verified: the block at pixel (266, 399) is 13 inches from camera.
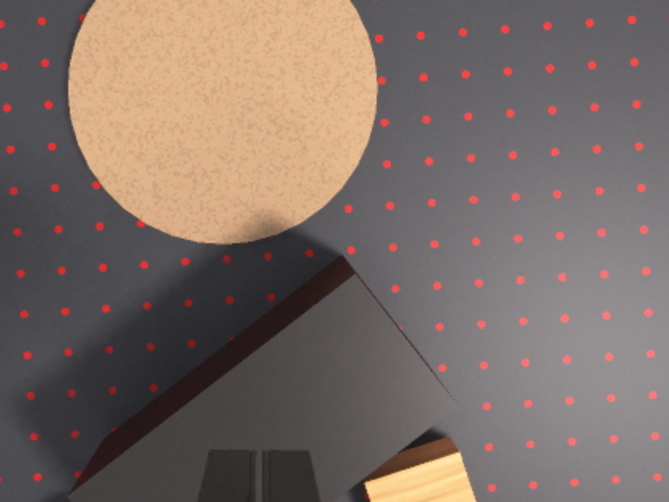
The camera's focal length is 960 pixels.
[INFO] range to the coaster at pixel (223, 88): 15.1 inches
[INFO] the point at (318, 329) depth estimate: 13 inches
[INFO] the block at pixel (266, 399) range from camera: 13 inches
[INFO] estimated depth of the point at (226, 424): 13 inches
